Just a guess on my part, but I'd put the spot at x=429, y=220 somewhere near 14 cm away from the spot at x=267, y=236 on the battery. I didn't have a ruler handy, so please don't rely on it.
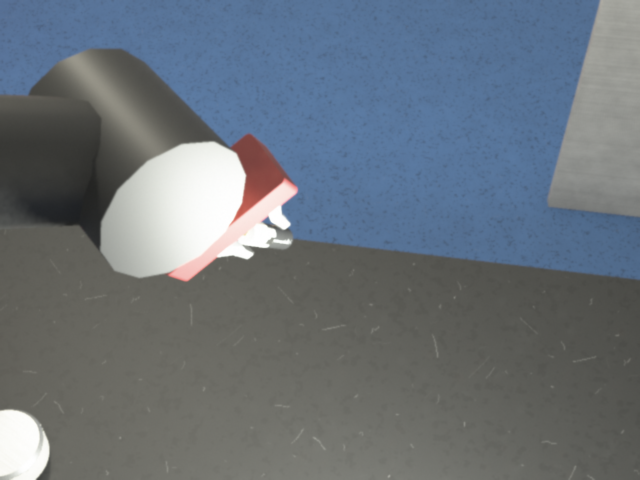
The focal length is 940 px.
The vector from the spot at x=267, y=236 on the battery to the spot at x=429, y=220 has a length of 154 cm.
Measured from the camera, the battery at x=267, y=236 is 71.2 cm away.
